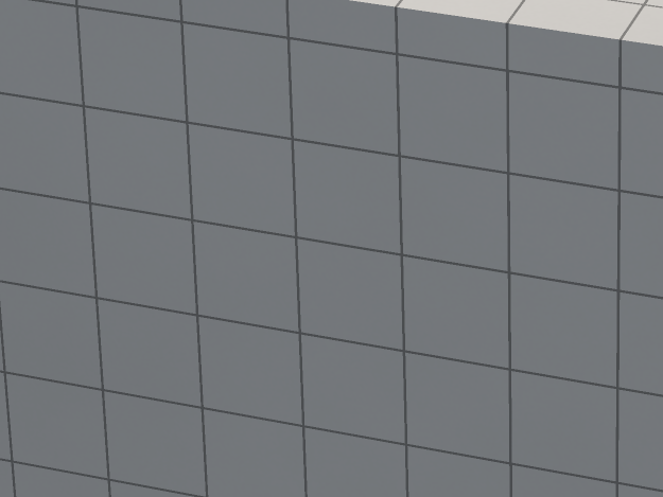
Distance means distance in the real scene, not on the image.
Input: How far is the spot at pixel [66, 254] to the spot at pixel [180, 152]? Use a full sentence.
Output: Taking depth into account, the spot at pixel [66, 254] and the spot at pixel [180, 152] are 3.3 cm apart.
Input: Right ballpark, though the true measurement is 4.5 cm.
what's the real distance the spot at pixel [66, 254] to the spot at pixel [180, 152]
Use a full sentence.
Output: Measured in 3D, the distance from the spot at pixel [66, 254] to the spot at pixel [180, 152] is 4.5 cm.
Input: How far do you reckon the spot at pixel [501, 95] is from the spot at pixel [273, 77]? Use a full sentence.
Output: The vector from the spot at pixel [501, 95] to the spot at pixel [273, 77] has a length of 5.4 cm.
